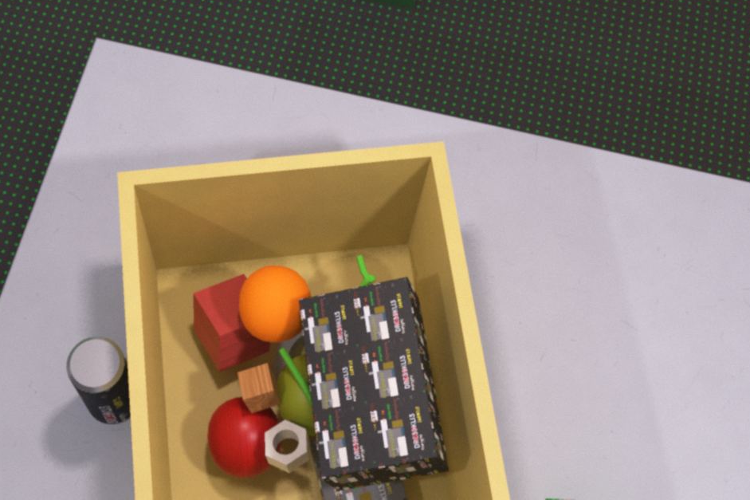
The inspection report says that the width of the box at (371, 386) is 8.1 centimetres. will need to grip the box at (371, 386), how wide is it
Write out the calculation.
Real span = 8.1 cm (given)
So the width is 8.1 cm.
